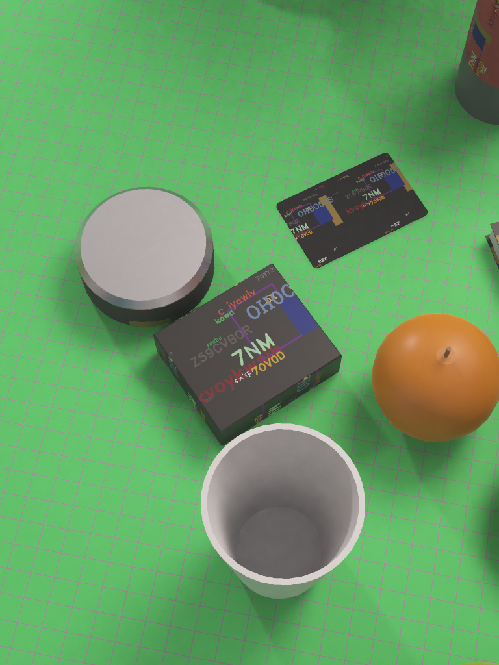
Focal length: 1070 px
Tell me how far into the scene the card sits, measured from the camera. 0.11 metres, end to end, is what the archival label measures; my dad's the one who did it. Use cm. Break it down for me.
True size ≈ 8.5 cm
Edges: (295, 236), (407, 181)
Apparent size = √((407 - 295)² + (236 - 181)²) = 125 px
Distance = focal length · true size / apparent size = 1070 · 8.5 / 125 = 72.8 cm
